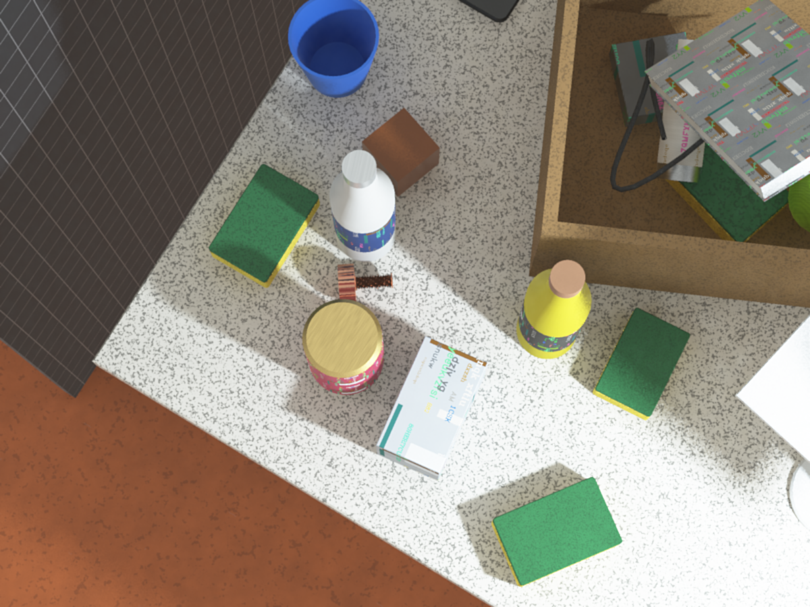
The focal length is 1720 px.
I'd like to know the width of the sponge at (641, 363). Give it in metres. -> Around 0.06 meters.
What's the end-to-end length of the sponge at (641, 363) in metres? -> Around 0.1 meters.
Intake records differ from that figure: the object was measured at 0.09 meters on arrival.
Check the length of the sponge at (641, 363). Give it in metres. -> 0.09 meters.
